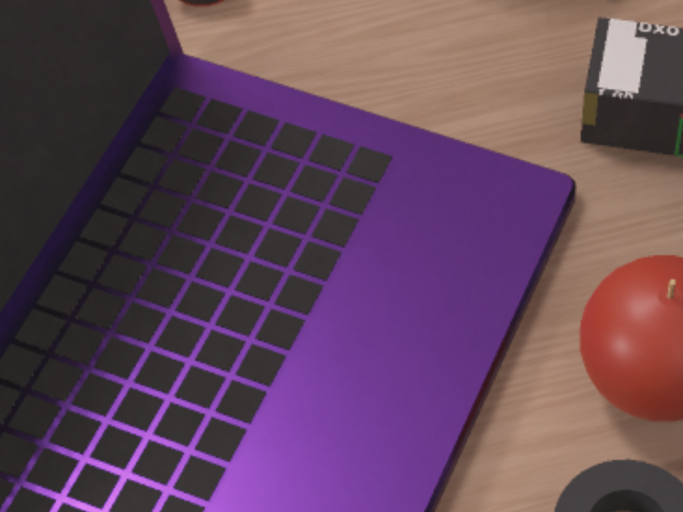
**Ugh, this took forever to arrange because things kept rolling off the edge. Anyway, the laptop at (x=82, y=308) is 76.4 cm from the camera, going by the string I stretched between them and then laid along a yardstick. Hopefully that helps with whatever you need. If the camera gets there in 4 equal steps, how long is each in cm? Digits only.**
19.1

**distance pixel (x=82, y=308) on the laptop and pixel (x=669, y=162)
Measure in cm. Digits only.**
27.4

